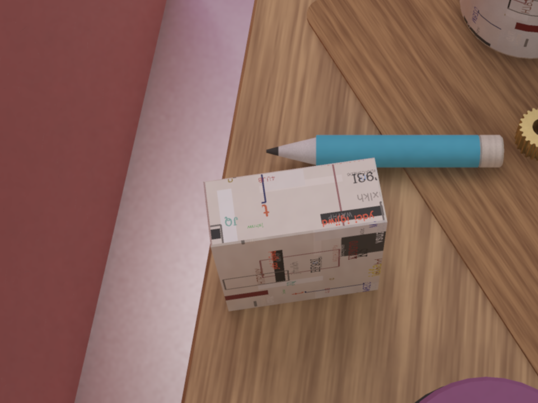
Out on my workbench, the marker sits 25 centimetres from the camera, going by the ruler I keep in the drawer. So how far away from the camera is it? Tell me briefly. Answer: Depth: 25 centimetres.
